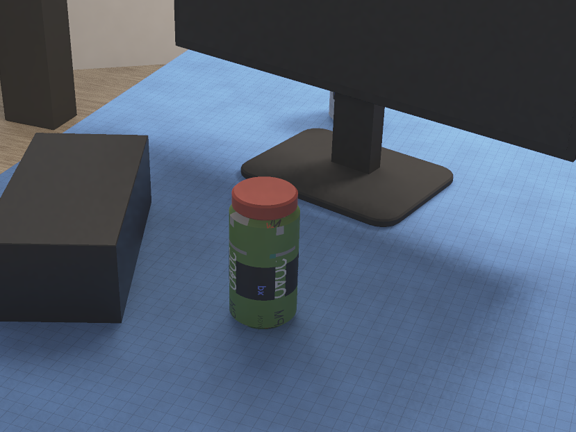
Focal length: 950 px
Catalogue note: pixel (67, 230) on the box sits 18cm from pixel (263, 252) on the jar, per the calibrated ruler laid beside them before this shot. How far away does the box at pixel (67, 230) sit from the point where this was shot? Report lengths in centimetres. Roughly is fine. 86cm
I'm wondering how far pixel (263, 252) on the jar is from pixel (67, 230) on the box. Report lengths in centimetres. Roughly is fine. 18cm
